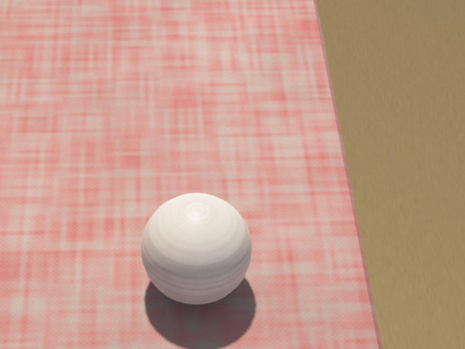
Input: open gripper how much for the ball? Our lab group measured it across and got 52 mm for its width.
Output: 52 mm
